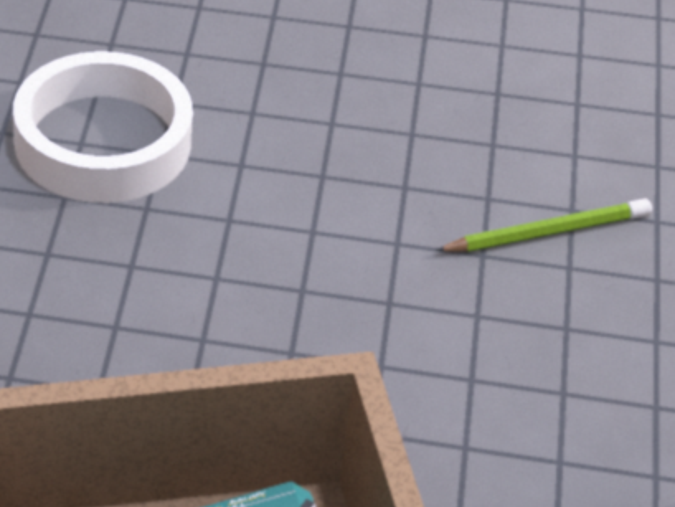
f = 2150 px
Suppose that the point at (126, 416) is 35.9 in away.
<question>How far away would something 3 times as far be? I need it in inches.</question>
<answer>107.7 in.</answer>
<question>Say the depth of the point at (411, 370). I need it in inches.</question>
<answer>40.6 in.</answer>
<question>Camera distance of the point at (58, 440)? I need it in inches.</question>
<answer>35.9 in.</answer>
